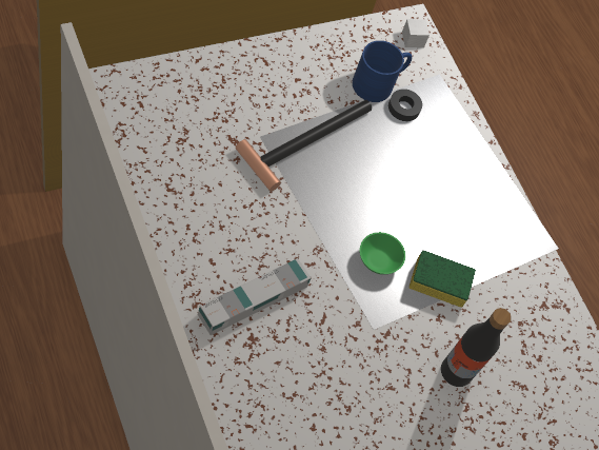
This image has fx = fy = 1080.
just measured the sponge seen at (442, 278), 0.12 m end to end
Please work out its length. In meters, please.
0.12 m
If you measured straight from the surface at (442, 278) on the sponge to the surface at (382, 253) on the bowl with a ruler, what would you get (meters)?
0.14 m
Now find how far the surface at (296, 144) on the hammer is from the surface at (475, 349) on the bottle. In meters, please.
0.61 m
